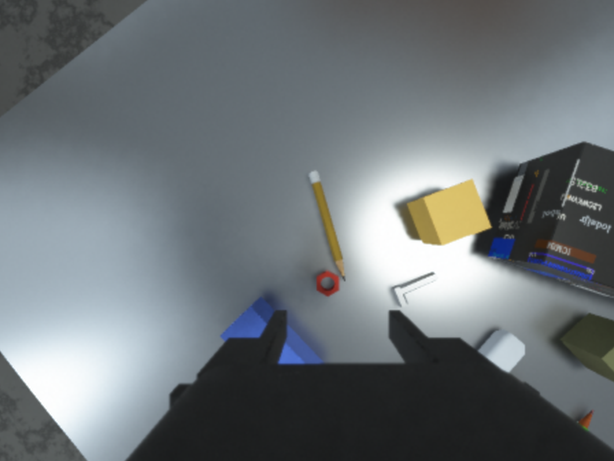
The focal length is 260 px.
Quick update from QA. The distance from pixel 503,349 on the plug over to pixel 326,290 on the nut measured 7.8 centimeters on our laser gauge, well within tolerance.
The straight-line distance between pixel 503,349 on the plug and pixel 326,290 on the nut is 7.8 centimeters.
